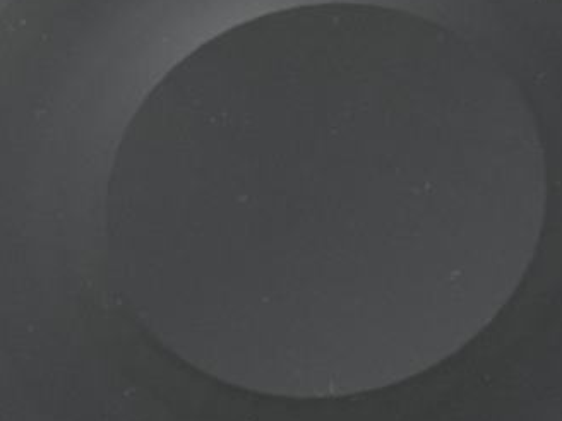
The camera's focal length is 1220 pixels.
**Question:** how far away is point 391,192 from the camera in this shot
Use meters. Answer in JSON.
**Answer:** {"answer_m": 0.282}

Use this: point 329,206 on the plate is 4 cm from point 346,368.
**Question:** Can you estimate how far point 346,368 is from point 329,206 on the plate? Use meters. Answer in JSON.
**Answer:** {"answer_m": 0.04}

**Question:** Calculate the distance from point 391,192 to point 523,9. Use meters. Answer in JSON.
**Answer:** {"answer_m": 0.055}

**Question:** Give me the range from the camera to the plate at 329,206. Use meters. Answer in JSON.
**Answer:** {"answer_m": 0.28}

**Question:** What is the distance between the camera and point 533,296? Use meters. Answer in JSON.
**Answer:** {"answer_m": 0.26}

